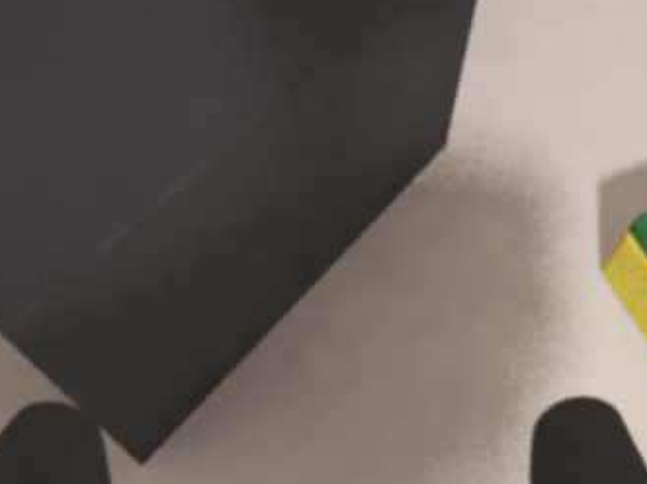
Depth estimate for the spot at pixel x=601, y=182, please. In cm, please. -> 23 centimetres
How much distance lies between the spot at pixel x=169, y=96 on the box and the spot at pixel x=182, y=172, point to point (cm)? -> 1.8 centimetres
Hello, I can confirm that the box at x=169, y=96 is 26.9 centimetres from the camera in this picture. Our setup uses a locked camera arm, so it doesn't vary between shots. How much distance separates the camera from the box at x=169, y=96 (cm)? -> 26.9 centimetres
